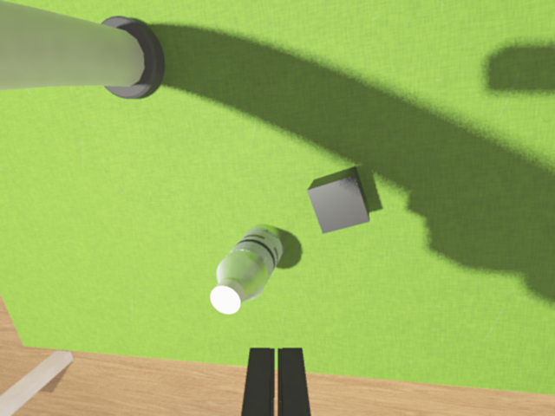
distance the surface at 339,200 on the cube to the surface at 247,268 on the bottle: 117 millimeters
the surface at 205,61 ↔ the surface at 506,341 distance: 490 millimeters
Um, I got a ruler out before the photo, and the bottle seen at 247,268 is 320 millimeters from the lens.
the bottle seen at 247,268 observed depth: 320 millimeters
